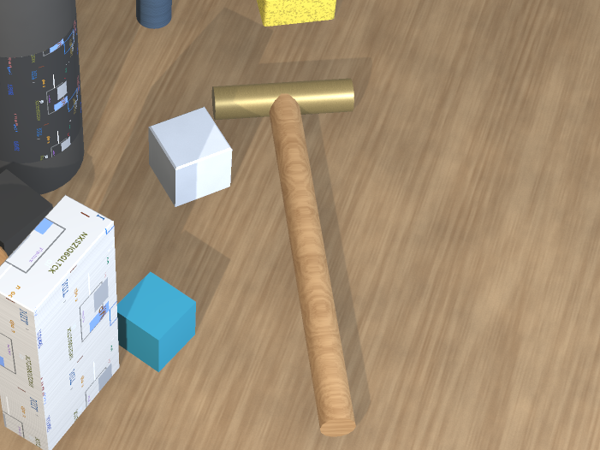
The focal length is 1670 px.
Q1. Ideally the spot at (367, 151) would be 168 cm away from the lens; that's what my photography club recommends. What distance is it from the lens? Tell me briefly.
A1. The spot at (367, 151) is at a depth of 132.1 cm.

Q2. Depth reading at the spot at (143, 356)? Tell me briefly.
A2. The depth of the spot at (143, 356) is 118.3 cm.

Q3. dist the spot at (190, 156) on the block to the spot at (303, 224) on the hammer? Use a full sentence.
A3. As the crow flies, the spot at (190, 156) on the block to the spot at (303, 224) on the hammer is 9.8 cm.

